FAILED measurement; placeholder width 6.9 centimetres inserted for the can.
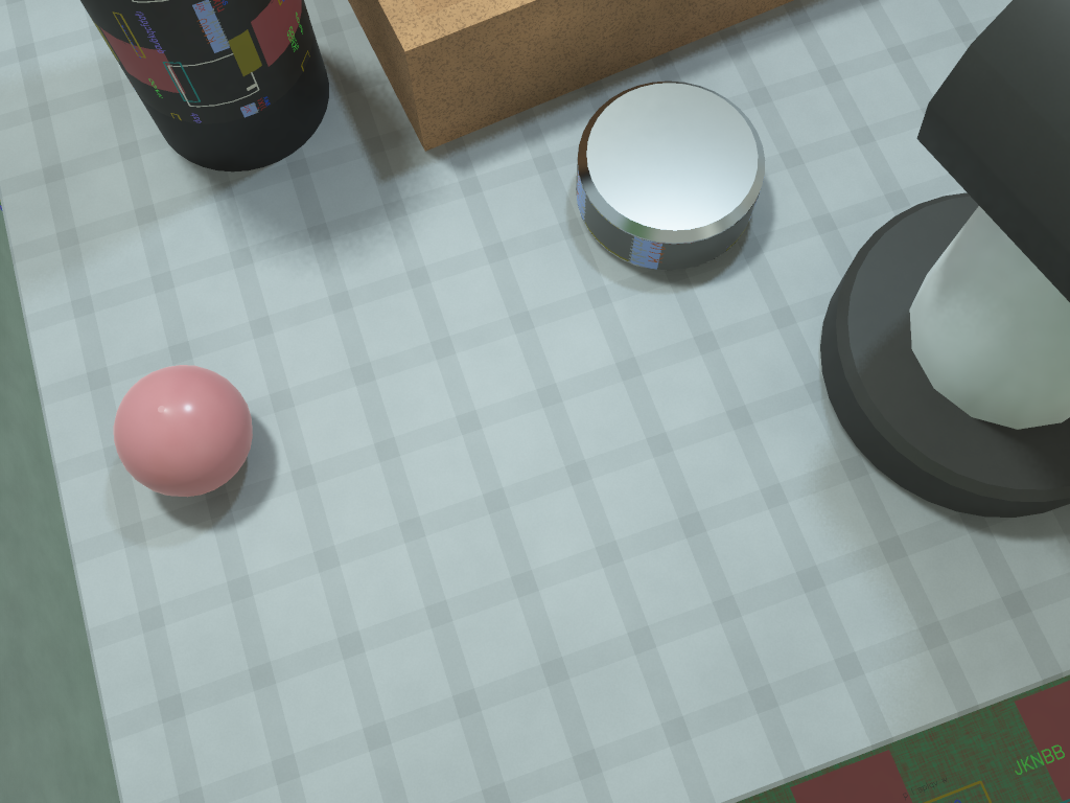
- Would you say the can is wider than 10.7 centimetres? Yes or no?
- No.
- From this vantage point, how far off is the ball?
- 40.7 centimetres.
